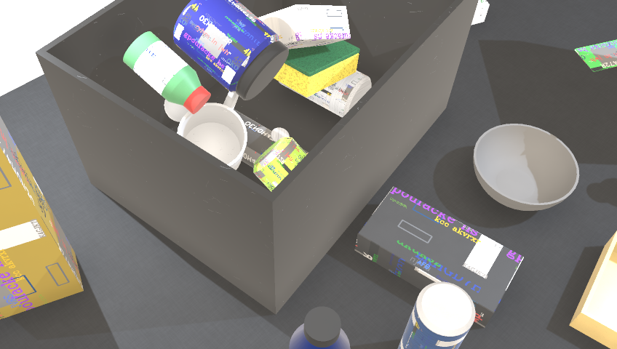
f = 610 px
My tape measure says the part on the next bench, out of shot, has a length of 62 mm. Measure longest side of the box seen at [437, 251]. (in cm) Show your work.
Distance ≈ 68.9 cm
Opposite edges: (372, 214), (504, 292)
Apparent size = √((504 - 372)² + (292 - 214)²) = 153 px
Actual size = distance × apparent size / focal length = 68.9 × 153 / 610 = 17.3 cm
